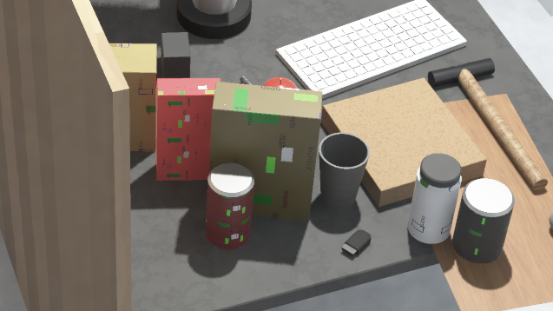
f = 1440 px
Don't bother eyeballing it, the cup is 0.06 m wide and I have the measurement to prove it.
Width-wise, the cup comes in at 0.06 m.
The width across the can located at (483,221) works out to 0.07 m.
